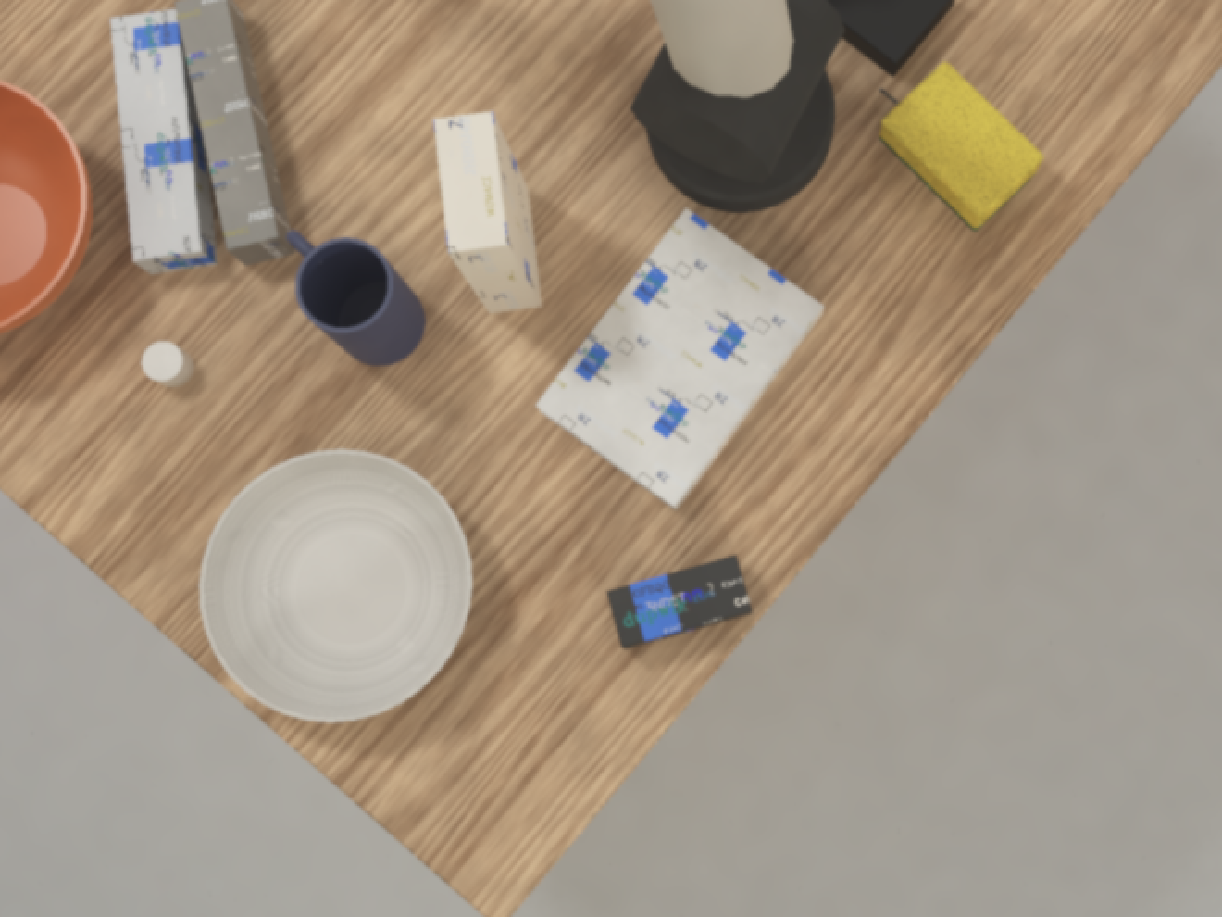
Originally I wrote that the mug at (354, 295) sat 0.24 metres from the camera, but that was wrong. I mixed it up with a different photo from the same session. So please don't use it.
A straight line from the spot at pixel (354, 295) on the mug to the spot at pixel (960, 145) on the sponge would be 0.45 metres long.
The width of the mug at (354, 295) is 0.07 metres.
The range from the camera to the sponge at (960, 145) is 1.26 metres.
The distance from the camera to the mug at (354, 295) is 1.28 metres.
